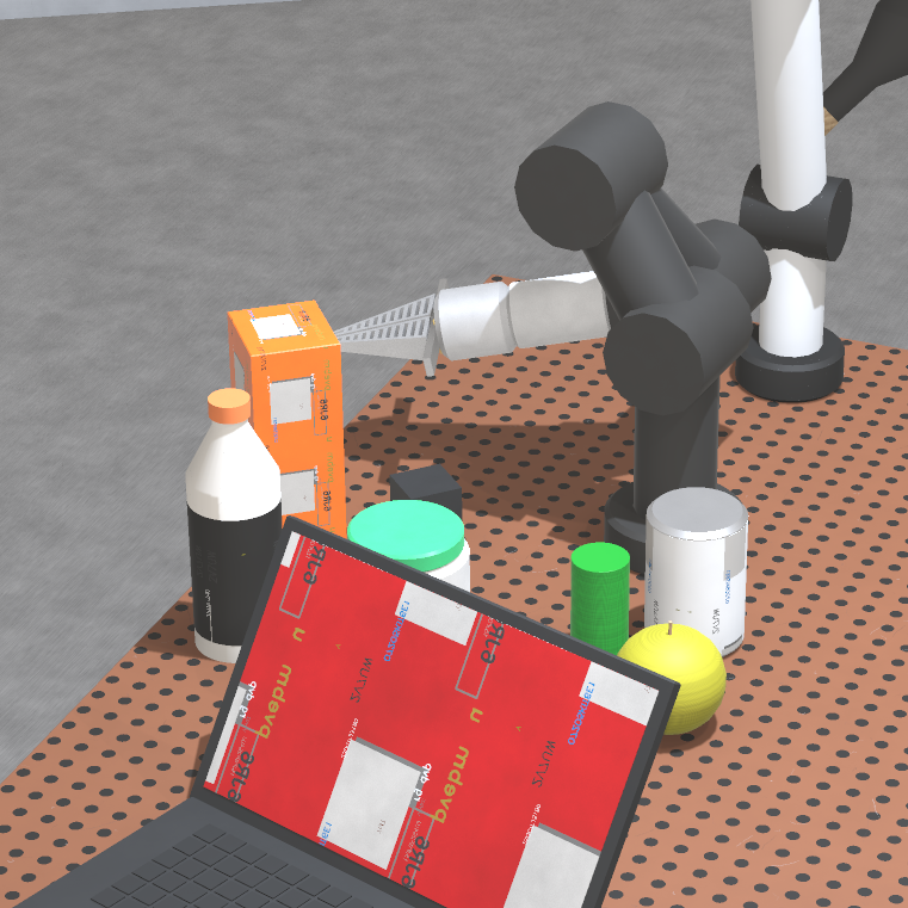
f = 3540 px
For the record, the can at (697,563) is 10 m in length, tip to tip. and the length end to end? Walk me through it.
10 m can't be right, so I'll go by the picture.
Depth ≈ 257.7 cm
Edge pixels: (693, 628), (698, 487)
Size in the image = √((698 - 693)² + (628 - 487)²) = 141 px
Real size = depth × size in the image / focal length = 257.7 × 141 / 3540 = 10.3 cm
